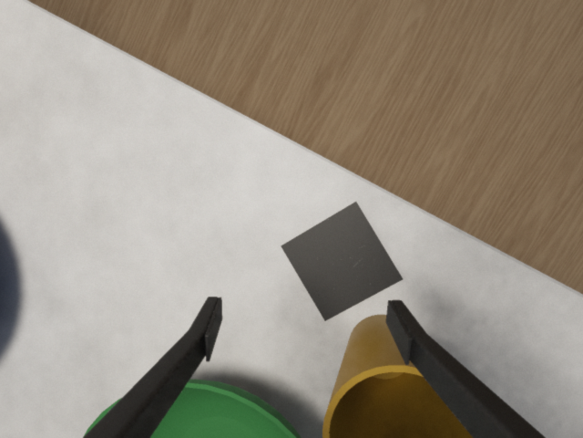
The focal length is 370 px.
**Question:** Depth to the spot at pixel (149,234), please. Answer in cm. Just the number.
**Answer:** 29.3

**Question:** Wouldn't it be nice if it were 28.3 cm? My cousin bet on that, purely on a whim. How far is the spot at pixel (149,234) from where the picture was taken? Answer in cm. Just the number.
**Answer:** 29.3

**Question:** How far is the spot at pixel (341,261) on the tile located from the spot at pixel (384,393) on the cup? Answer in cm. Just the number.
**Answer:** 9.1

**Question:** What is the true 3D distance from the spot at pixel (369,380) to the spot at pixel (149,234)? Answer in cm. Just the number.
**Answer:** 19.6

